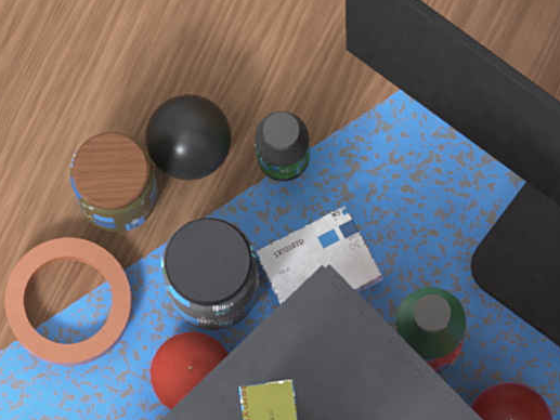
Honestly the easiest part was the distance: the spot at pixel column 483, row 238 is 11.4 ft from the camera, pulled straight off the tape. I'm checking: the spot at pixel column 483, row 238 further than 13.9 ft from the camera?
no

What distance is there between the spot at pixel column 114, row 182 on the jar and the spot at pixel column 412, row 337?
about 0.9 ft

